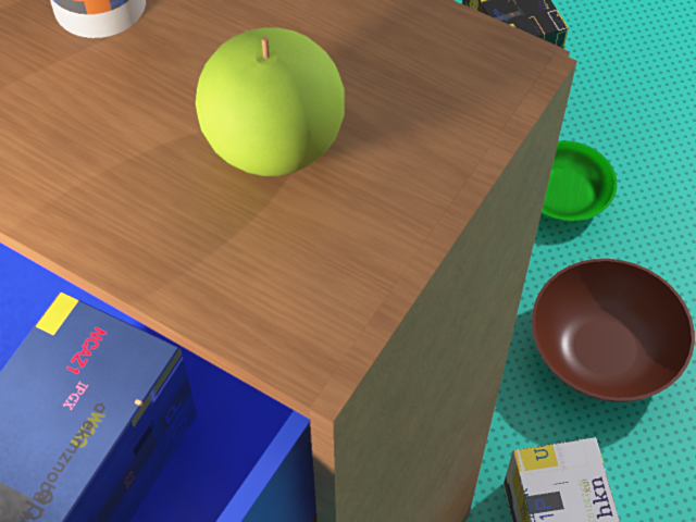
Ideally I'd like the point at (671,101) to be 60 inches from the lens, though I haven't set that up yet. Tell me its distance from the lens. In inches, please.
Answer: about 50 inches
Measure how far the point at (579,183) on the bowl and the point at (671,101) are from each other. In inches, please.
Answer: about 6 inches
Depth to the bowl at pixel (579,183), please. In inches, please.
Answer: about 47.6 inches
